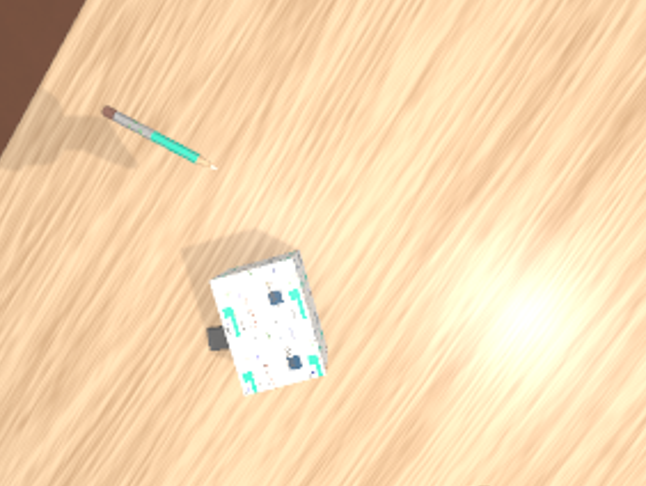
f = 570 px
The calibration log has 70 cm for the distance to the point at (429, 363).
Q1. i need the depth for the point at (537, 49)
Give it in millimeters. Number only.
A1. 673

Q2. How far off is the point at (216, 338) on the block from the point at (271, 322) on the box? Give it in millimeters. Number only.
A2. 128

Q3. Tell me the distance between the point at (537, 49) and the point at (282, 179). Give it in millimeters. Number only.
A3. 329

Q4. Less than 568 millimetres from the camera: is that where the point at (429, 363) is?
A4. no

